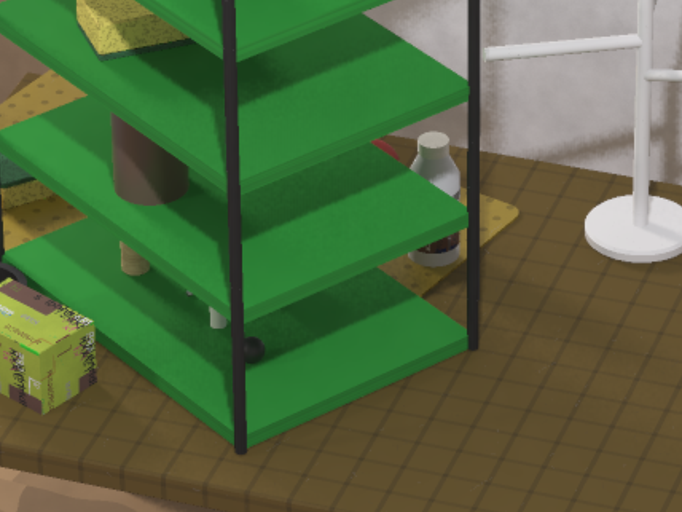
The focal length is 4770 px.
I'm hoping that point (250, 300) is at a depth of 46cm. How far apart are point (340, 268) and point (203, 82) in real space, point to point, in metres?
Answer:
0.21 m
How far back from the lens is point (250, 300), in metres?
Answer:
4.29 m
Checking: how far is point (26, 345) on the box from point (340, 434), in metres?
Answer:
0.3 m
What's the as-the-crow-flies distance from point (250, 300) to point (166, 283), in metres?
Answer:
0.29 m
